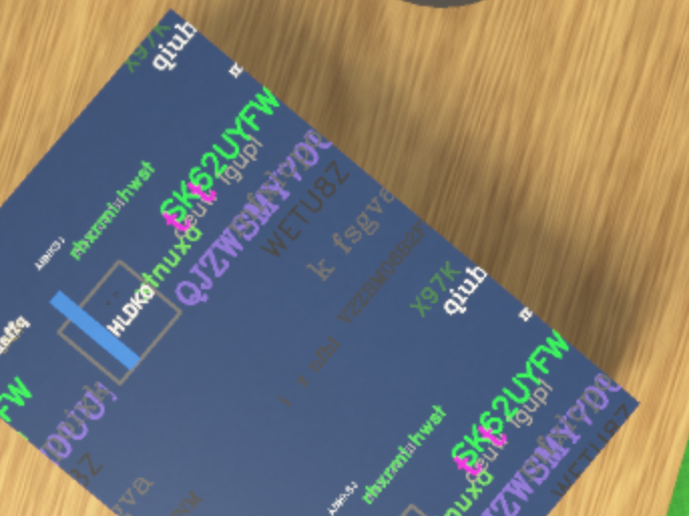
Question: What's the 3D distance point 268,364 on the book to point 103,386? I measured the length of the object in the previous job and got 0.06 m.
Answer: 0.057 m

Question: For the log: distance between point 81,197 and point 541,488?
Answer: 0.187 m

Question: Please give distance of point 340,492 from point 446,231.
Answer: 0.105 m

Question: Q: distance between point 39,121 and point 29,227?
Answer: 0.054 m

